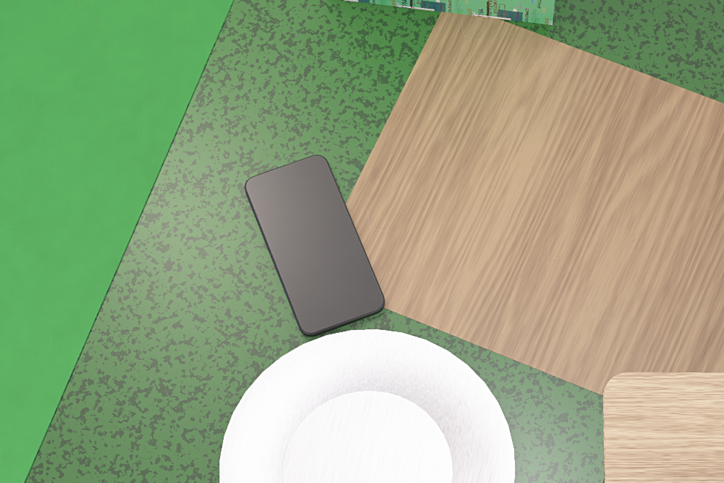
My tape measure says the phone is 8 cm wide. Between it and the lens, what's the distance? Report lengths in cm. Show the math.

True size = 8.0 cm (from the question)
Endpoints: (273, 261), (355, 228)
Size in pixels = √((355 − 273)² + (261 − 228)²) = 88 px
Focal length ≈ 2100 px
Distance = focal length × true size / size in pixels = 2100 × 8.0 / 88 = 190.9 cm
